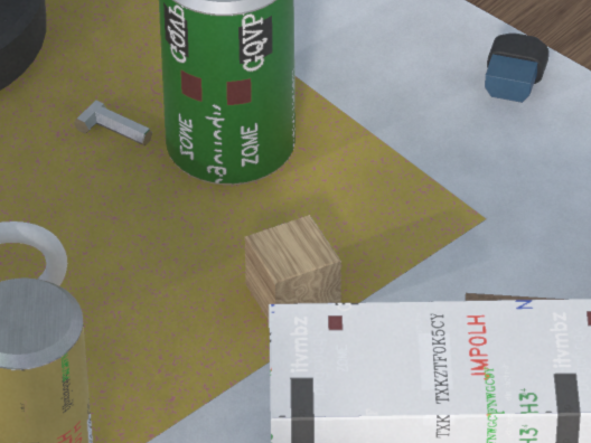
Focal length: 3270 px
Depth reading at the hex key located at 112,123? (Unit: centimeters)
Maybe 167 cm.
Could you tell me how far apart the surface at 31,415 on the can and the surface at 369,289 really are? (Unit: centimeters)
I get 25 cm.
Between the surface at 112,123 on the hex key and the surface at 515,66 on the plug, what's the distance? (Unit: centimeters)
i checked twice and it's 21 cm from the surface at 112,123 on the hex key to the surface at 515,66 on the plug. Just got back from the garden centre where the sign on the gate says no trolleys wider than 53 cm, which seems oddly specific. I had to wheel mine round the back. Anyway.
From what you told me, 21 cm.
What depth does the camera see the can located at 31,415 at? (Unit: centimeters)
It's 141 cm away.
